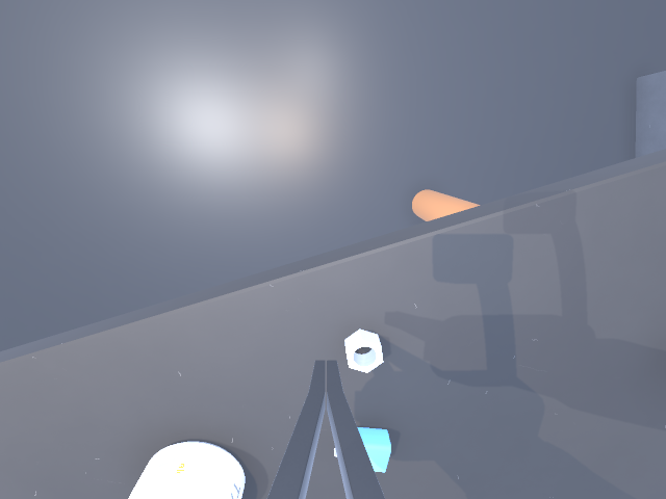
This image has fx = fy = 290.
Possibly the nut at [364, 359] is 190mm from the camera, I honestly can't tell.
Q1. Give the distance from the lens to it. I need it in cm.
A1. 22

